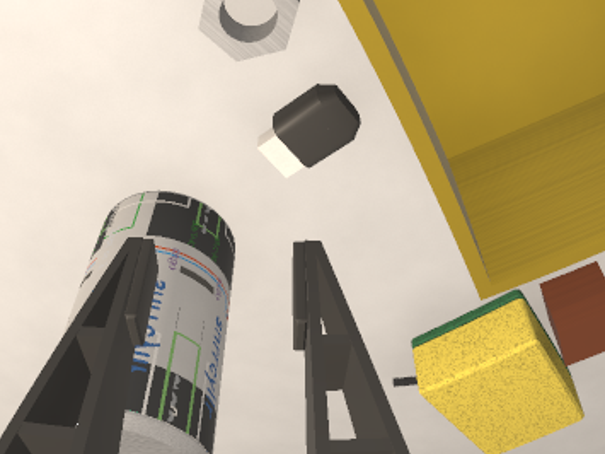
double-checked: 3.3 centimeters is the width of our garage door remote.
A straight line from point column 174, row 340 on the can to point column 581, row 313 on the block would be 20.6 centimeters long.
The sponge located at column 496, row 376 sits 29.4 centimeters from the camera.
